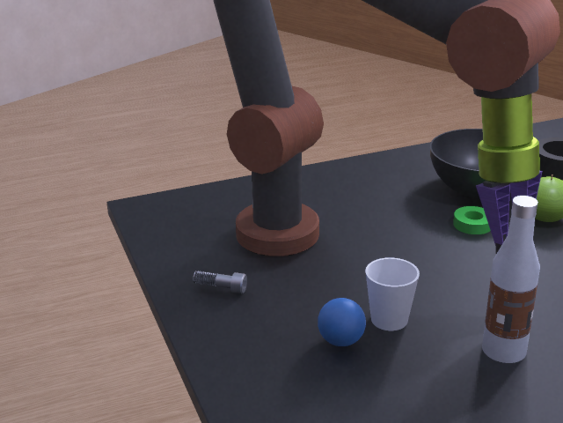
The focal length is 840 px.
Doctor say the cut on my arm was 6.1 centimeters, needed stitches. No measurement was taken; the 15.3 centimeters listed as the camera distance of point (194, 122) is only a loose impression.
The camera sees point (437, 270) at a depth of 133.4 centimeters.
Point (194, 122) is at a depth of 418.6 centimeters.
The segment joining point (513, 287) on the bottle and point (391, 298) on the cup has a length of 17.1 centimeters.
